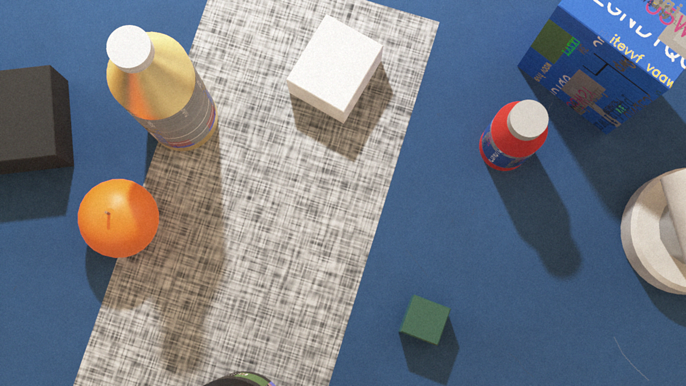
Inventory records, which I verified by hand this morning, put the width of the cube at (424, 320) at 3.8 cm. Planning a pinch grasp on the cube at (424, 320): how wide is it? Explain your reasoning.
Actual span = 3.8 cm, as given
There's nothing to calculate: the width is 3.8 cm.
